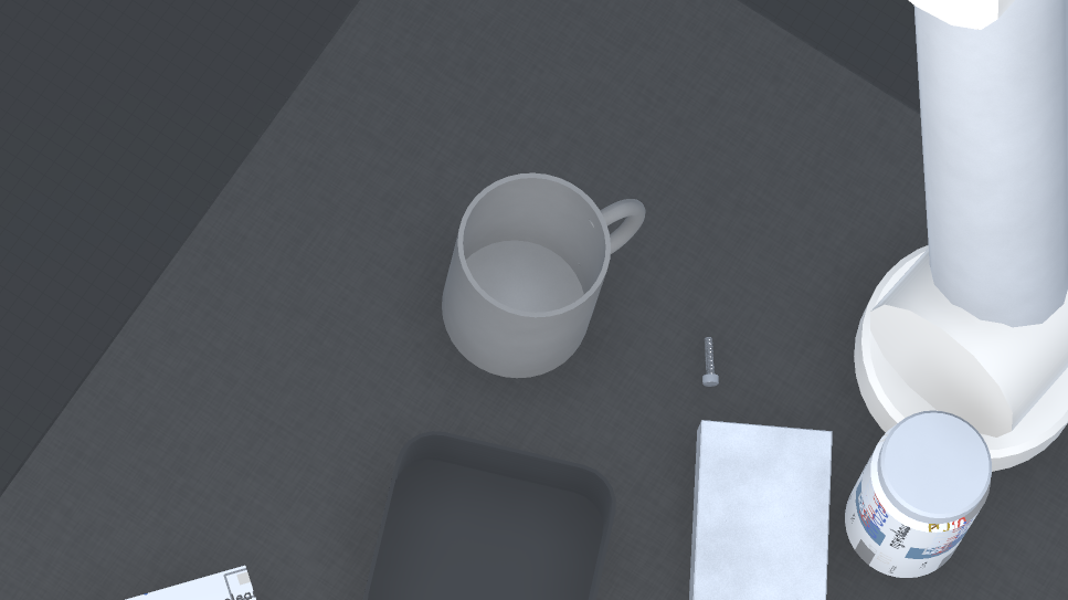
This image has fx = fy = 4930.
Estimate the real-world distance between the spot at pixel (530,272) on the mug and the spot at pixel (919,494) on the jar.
around 0.29 meters

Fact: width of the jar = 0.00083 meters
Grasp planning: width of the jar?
Roughly 0.07 meters. The 0.00083 meters figure must have the wrong number or unit.

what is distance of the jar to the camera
around 2.8 meters

